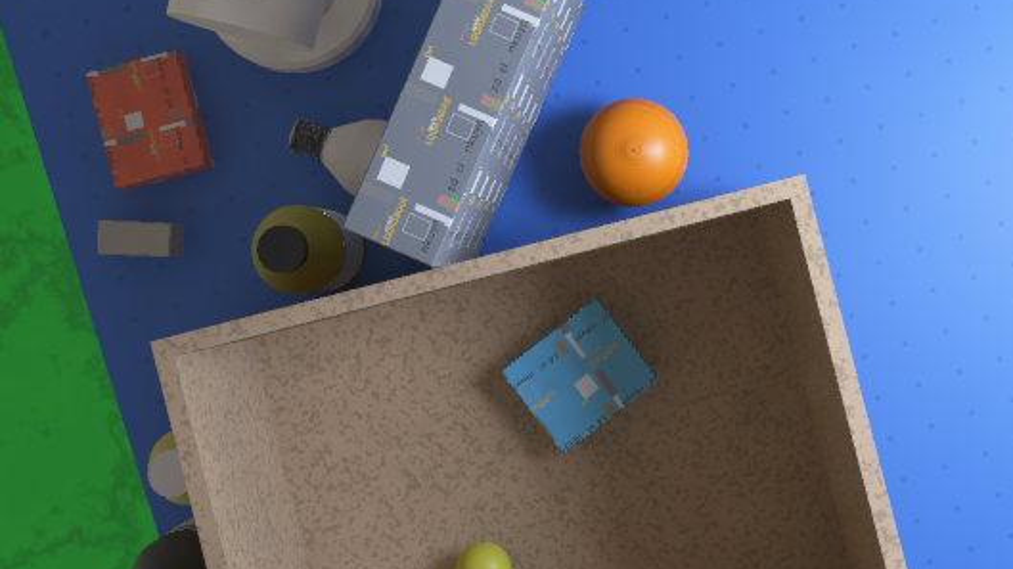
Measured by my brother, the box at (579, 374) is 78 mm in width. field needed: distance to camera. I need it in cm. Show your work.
Physical span = 7.8 cm (your figure)
Endpoints: (532, 411), (627, 338)
Apparent span = √((627 - 532)² + (411 - 338)²) = 120 px
Focal length ≈ 1710 px
Depth = focal length × physical span / apparent span = 1710 × 7.8 / 120 = 111.2 cm
